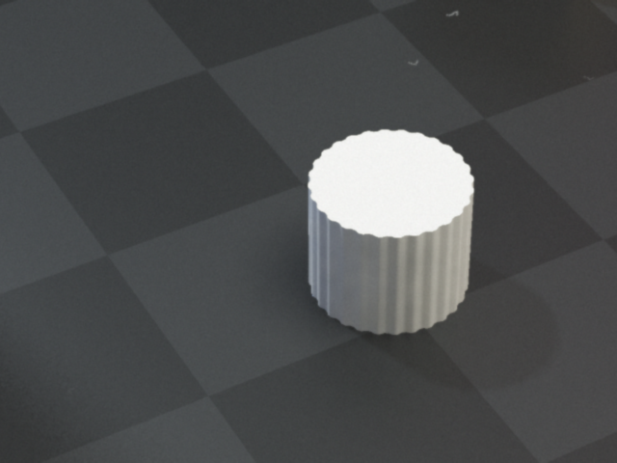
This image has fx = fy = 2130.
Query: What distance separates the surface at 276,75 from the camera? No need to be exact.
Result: The z-distance from the camera to the surface at 276,75 is 20 inches.
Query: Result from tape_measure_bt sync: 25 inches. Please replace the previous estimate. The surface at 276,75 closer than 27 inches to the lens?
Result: Yes.
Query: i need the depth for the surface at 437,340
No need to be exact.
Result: The distance from the camera to the surface at 437,340 is 22 inches.
